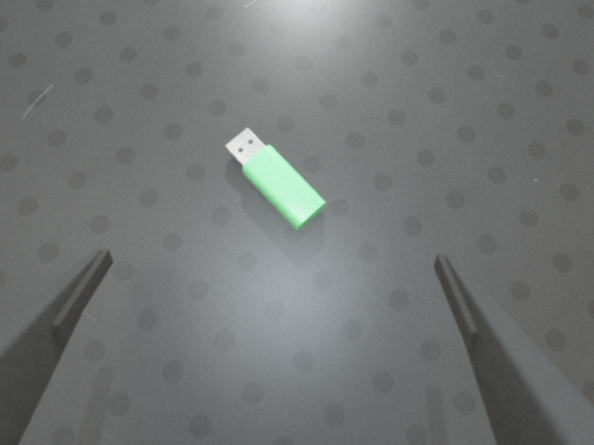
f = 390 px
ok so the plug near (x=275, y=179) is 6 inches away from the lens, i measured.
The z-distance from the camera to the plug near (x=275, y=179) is 6 inches.
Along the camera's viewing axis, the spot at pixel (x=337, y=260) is 6 inches out.
